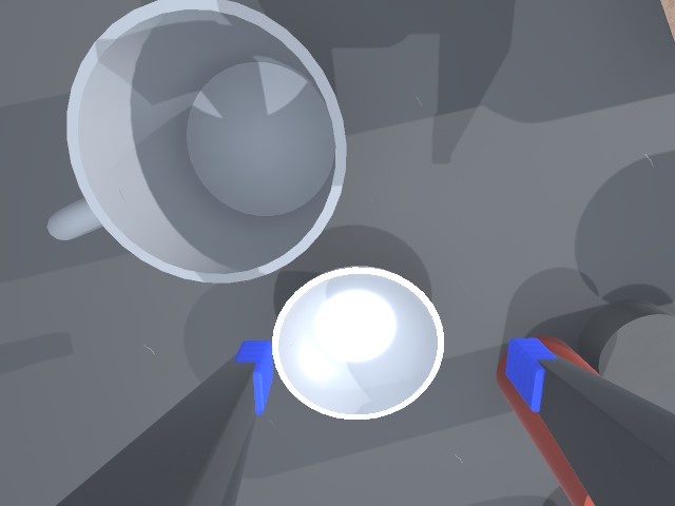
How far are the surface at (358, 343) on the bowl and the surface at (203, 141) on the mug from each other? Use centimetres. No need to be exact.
About 13 centimetres.
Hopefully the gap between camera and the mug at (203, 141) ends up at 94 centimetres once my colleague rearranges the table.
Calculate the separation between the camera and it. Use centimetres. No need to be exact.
I'd say 19 centimetres.
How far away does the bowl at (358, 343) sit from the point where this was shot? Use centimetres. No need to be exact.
Maybe 22 centimetres.
